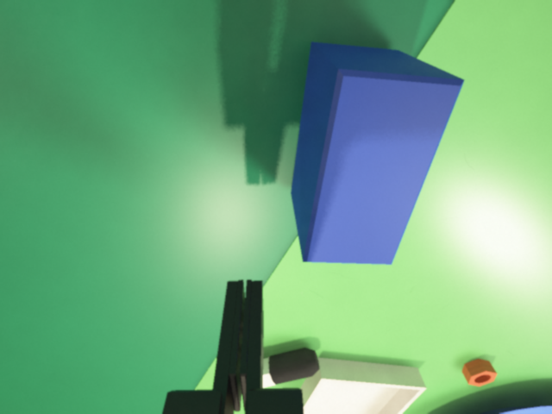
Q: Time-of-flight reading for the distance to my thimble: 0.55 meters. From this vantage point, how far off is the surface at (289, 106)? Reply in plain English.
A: The surface at (289, 106) sits 0.134 meters from the camera.
